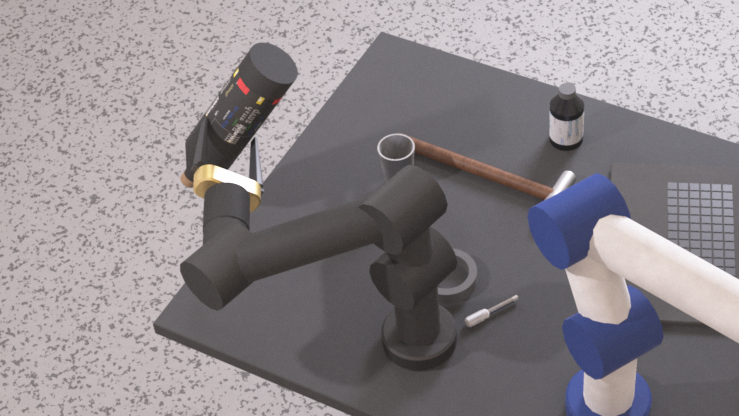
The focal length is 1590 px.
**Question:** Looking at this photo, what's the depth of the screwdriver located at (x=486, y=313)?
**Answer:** The depth is 2.64 meters.

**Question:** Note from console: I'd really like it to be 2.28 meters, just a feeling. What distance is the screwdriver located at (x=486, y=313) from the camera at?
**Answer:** I'd say 2.64 meters.

